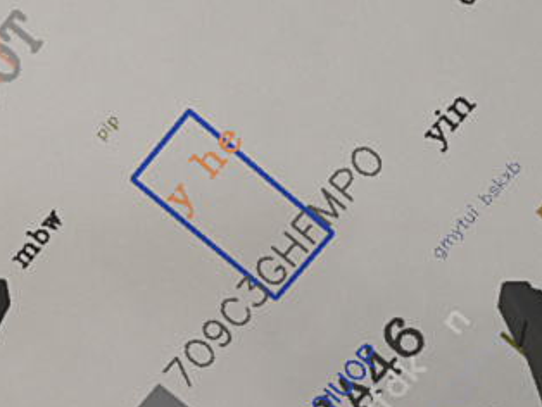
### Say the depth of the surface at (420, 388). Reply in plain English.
The distance between the lens and the surface at (420, 388) is 21.4 cm.

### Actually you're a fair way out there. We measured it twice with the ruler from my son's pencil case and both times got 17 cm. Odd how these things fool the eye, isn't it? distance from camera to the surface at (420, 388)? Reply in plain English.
The scene depth at the surface at (420, 388) is 17 cm.

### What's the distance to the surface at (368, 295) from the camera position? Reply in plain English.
The scene depth at the surface at (368, 295) is 16.7 cm.

